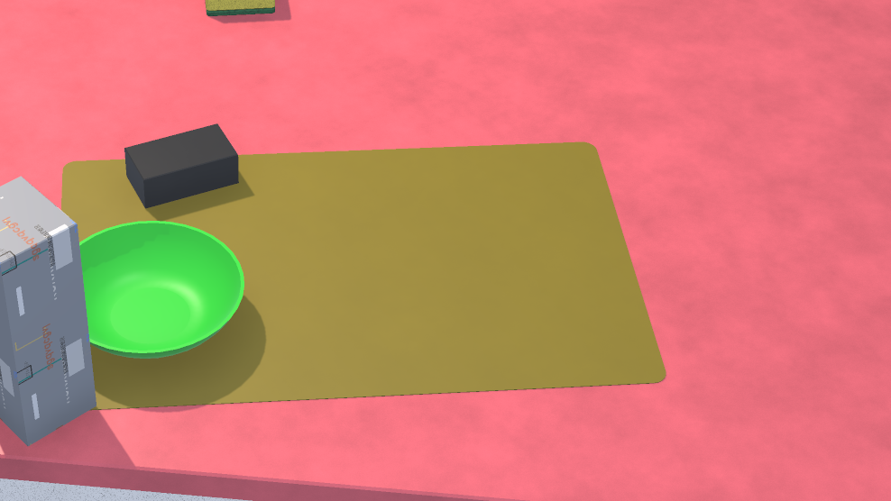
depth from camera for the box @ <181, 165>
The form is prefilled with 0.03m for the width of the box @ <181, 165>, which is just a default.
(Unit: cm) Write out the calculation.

Physical size ≈ 5.9 cm
Opposite edges: (174, 135), (190, 196)
Size in pixels = sqrt((190 - 174)^2 + (196 - 135)^2) = 63 px
Focal length ≈ 1720 px
Distance = focal length * physical size / size in pixels = 1720 * 5.9 / 63 = 161.1 cm
